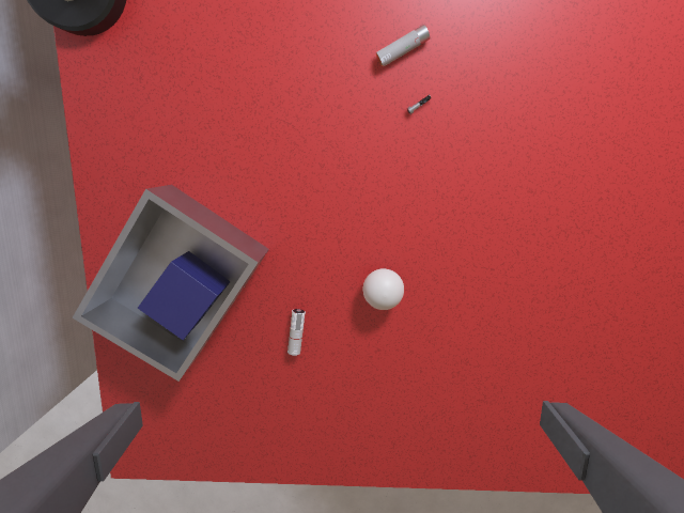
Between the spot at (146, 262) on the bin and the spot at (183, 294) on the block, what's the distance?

7.5 centimetres.

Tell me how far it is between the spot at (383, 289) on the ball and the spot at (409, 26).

25.2 centimetres.

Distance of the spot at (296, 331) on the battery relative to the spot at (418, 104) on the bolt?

26.6 centimetres.

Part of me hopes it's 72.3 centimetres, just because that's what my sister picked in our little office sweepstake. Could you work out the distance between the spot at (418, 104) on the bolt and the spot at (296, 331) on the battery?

26.6 centimetres.

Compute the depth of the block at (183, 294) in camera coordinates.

40.8 centimetres.

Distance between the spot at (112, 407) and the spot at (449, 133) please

38.6 centimetres.

